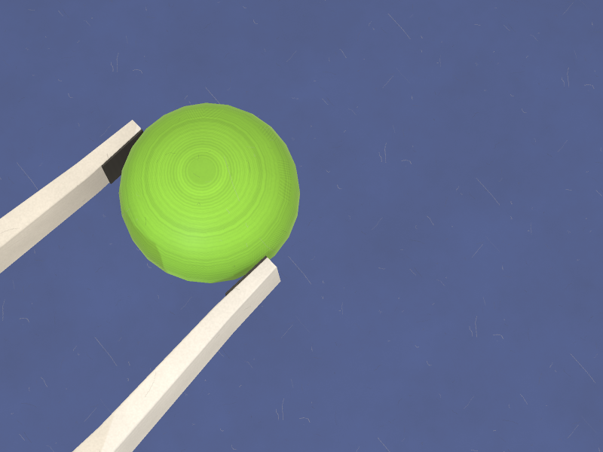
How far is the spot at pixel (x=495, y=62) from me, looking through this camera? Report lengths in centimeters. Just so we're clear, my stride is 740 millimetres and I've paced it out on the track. 180.2
